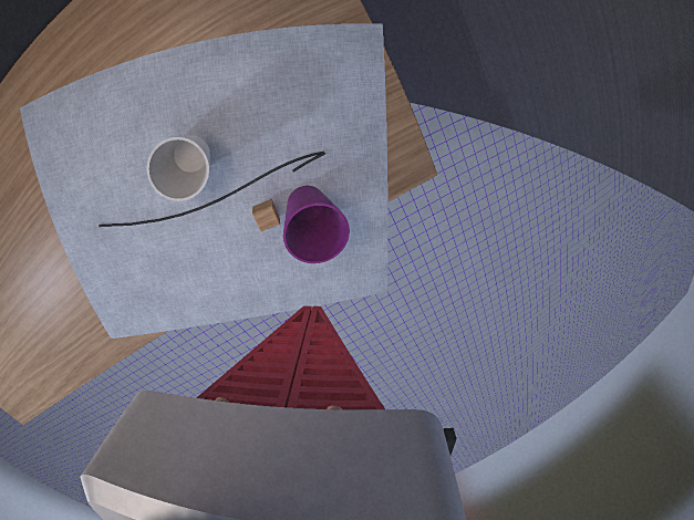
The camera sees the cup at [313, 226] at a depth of 471 mm.
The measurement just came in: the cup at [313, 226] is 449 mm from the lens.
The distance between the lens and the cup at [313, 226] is 449 mm.
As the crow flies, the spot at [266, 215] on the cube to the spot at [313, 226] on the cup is 68 mm.
